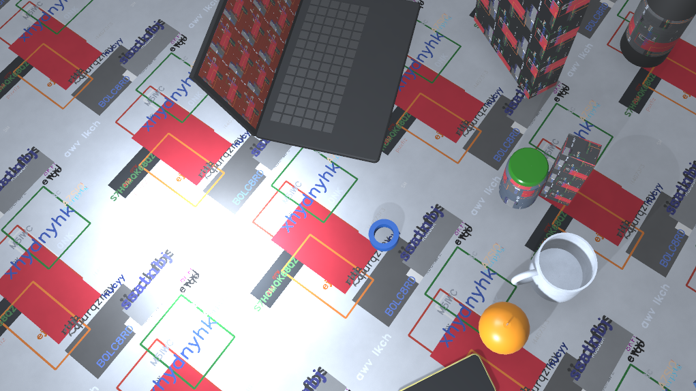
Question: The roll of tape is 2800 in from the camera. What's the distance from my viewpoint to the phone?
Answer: 40 in, roughly.

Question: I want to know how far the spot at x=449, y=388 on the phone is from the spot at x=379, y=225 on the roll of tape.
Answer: Somewhere around 10.7 in.

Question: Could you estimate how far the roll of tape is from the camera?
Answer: It looks closer to 43.6 in, so I'd double-check that 2800 in.

